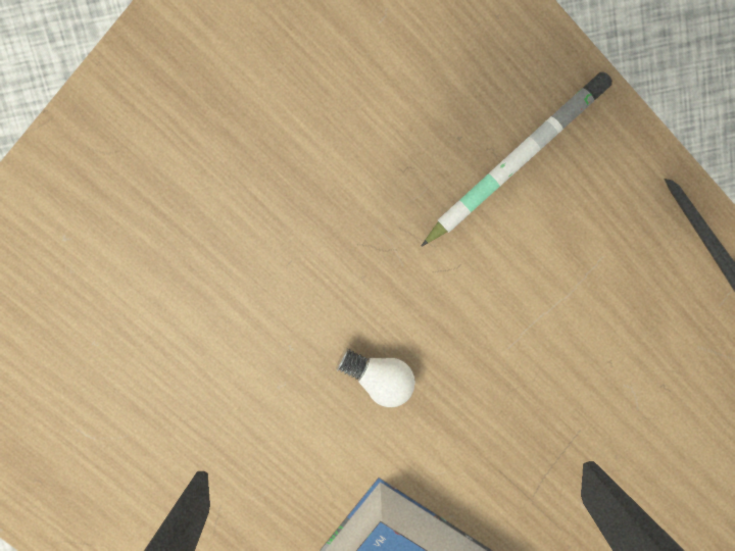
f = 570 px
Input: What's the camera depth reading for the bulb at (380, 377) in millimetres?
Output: 256 millimeters
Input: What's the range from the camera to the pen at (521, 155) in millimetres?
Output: 247 millimeters
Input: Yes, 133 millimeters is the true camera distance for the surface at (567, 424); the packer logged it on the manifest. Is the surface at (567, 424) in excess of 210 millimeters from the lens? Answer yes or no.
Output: no
